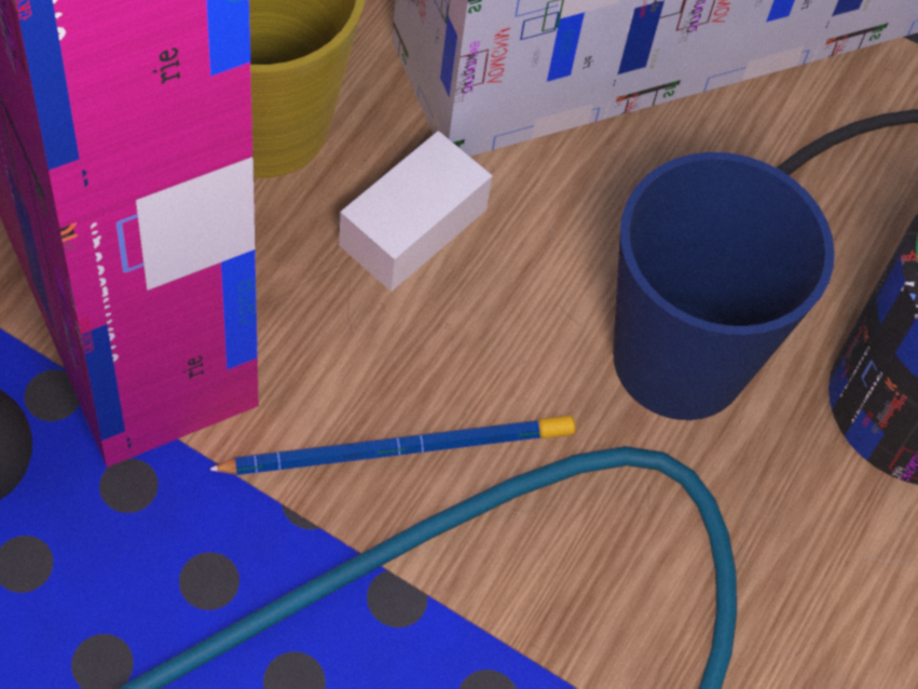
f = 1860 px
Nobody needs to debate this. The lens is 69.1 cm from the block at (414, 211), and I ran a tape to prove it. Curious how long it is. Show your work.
Depth ≈ 69.1 cm (as stated)
Endpoints: (356, 260), (472, 160)
Size in pixels = √((472 - 356)² + (260 - 160)²) = 153 px
Actual size = depth · size in pixels / focal length = 69.1 · 153 / 1860 = 5.7 cm
